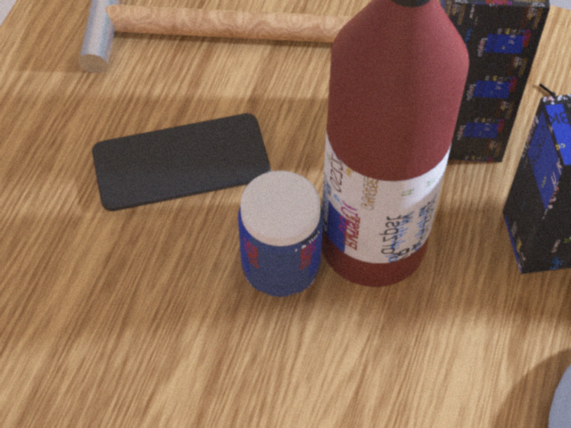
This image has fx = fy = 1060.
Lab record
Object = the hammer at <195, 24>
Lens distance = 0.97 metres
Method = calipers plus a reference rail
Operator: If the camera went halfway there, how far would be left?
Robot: 0.485 metres
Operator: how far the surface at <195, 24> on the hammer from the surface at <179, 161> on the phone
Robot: 0.144 metres
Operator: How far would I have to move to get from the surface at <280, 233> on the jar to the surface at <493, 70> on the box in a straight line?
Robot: 0.209 metres
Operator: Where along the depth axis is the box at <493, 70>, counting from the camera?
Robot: 0.812 metres
